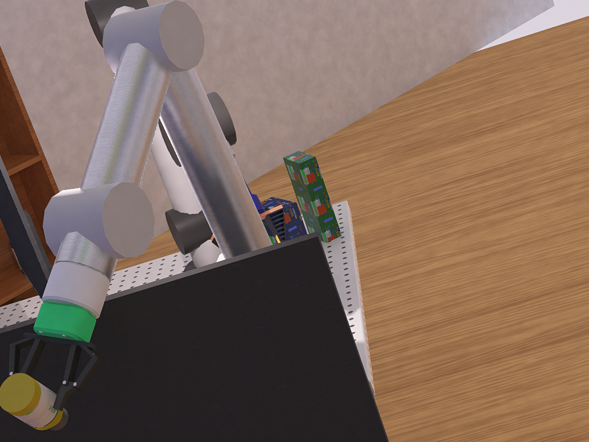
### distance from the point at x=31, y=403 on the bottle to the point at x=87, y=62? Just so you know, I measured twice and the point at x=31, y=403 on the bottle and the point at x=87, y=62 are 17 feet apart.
The segment joining the point at x=31, y=403 on the bottle and the point at x=87, y=62 has a length of 17 feet.

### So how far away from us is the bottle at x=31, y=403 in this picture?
The camera is separated from the bottle at x=31, y=403 by 6.4 feet.

